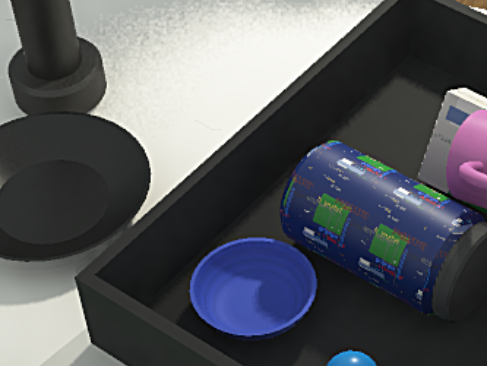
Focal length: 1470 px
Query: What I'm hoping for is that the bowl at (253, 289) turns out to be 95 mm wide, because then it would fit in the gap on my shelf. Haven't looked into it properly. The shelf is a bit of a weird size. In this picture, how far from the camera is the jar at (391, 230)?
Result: The camera is 1043 mm from the jar at (391, 230).
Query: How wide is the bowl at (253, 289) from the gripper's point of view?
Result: 92 mm, roughly.
